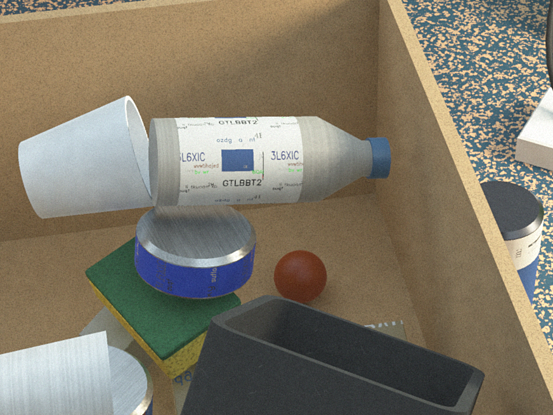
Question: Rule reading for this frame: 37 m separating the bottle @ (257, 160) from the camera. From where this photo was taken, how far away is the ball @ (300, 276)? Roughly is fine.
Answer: 43 inches

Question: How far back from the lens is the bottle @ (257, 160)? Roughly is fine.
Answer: 37 m can't be right. It looks like about 37 inches.

